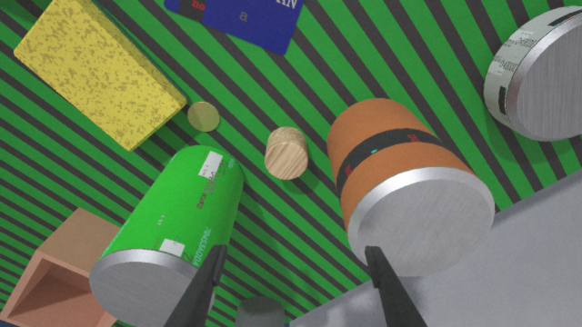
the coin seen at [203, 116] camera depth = 0.229 meters
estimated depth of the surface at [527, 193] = 0.27 meters
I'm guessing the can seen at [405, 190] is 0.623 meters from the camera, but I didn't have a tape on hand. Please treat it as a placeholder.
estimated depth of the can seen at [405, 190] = 0.133 meters
